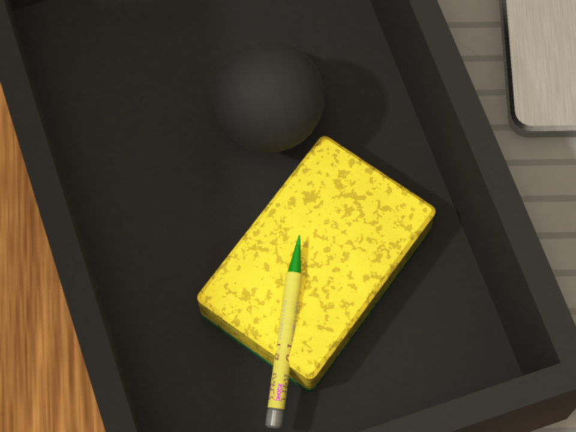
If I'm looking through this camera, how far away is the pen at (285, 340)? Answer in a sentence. Its depth is about 25.4in.
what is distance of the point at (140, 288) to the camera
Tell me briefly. Maybe 27in.
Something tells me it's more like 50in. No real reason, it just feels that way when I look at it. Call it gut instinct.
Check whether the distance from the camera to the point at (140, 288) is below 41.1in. Yes
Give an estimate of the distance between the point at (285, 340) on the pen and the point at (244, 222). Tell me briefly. Around 3.1in.
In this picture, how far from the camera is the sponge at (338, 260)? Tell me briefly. 26in or so.
